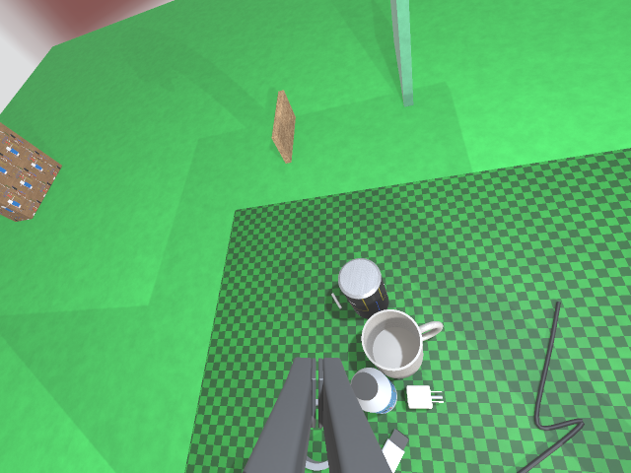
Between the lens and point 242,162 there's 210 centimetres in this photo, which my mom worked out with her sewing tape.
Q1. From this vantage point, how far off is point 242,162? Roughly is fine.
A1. 210 centimetres.

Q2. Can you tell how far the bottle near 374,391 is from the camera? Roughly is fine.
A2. 37 centimetres.

